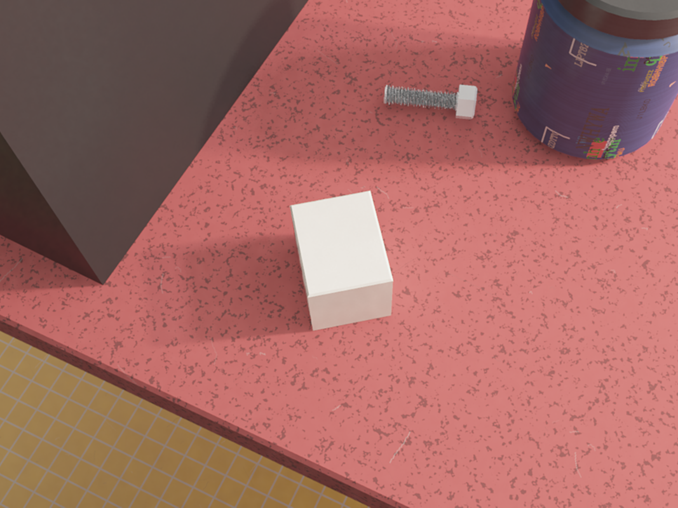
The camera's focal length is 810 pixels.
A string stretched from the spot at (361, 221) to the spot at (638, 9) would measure 5.5 in.
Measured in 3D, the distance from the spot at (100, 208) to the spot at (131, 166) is 0.9 in.
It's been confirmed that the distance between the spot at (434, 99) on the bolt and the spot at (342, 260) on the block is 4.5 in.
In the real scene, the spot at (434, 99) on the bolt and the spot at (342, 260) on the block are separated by 4.5 in, point to point.
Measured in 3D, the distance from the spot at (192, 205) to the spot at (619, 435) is 8.5 in.
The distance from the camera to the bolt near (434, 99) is 15.6 in.
